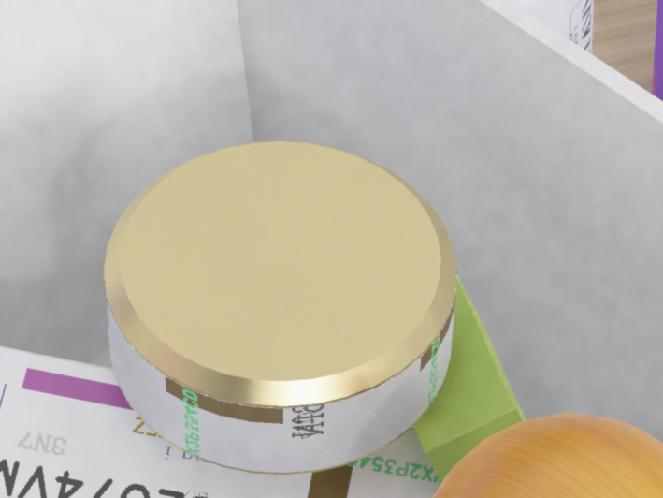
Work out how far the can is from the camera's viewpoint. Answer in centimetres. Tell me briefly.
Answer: 60.4 cm, roughly.
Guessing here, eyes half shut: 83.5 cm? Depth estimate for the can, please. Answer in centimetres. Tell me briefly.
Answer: Close to 60.4 cm.
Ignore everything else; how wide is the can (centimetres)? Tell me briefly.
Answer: Maybe 8.2 cm.
